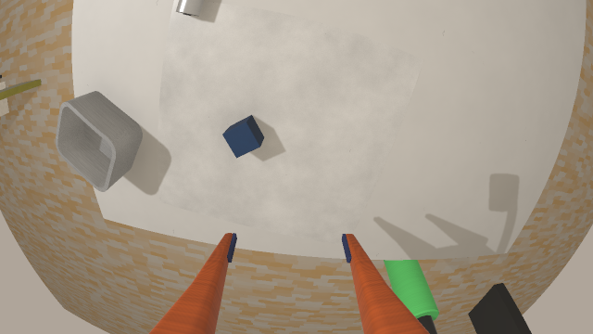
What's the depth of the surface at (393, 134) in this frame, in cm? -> Looks like 27 cm.
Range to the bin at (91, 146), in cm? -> The depth is 28 cm.
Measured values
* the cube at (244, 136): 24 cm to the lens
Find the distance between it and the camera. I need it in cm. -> The answer is 24 cm.
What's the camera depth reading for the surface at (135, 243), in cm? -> 162 cm from the camera.
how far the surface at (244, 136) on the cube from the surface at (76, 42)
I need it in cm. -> It comes to 29 cm.
